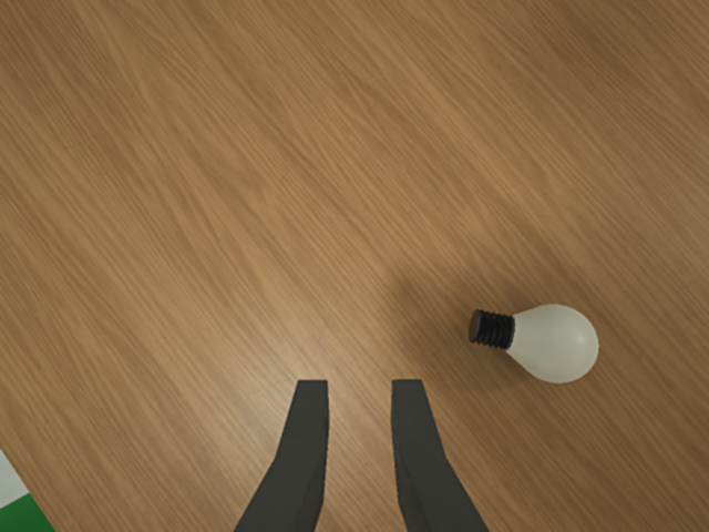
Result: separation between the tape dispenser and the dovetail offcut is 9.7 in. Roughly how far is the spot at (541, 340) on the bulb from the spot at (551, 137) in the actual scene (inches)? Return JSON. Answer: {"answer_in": 4.3}
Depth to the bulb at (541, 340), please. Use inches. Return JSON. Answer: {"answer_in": 7.5}
